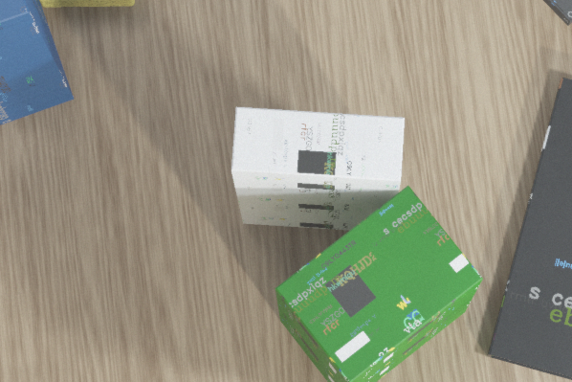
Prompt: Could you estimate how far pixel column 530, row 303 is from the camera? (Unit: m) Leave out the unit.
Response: 1.35

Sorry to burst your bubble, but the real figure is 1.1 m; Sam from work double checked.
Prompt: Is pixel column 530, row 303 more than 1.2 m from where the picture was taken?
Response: no

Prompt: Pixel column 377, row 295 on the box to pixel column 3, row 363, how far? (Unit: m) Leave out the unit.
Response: 0.22

